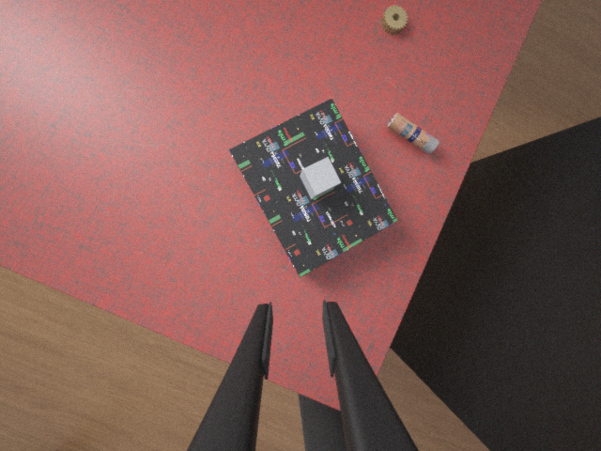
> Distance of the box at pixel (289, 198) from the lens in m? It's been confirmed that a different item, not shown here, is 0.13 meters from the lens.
0.275 meters
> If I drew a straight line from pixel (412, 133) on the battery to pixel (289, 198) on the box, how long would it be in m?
0.192 meters
